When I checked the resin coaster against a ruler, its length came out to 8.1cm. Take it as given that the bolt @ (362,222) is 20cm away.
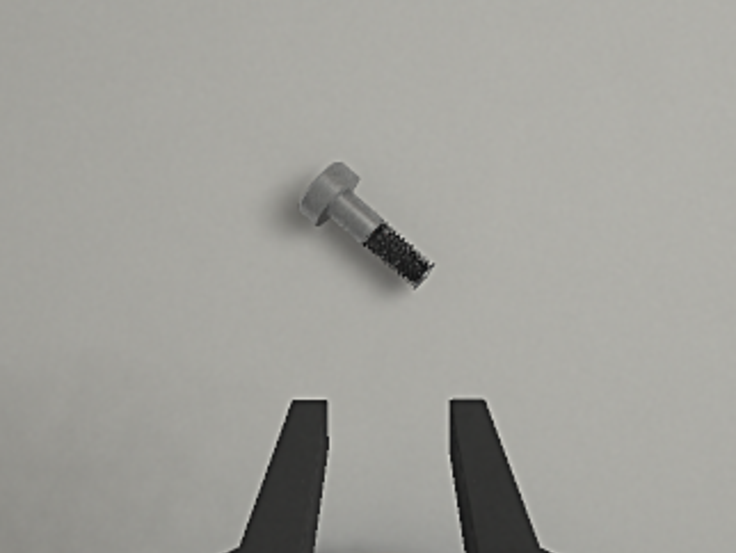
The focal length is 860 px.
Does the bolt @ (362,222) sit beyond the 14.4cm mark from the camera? Yep.
